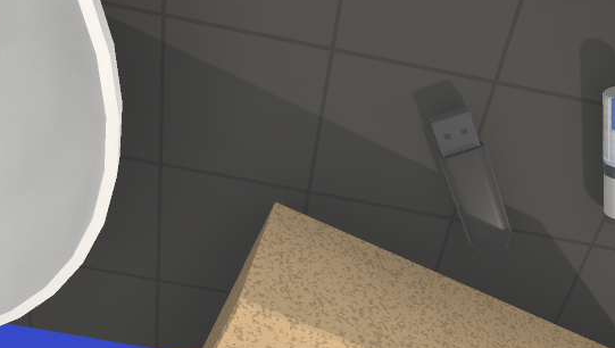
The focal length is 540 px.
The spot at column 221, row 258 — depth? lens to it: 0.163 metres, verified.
0.163 metres.
